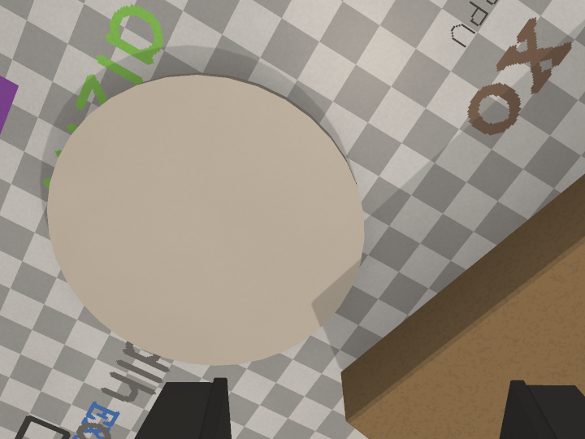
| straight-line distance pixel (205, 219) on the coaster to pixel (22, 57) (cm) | 5.9 |
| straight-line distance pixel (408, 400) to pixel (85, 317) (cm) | 9.6 |
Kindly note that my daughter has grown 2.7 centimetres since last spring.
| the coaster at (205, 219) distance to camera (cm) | 14.3 |
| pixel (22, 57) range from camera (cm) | 13.2 |
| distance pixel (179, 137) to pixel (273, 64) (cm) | 2.9 |
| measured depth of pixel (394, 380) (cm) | 14.3 |
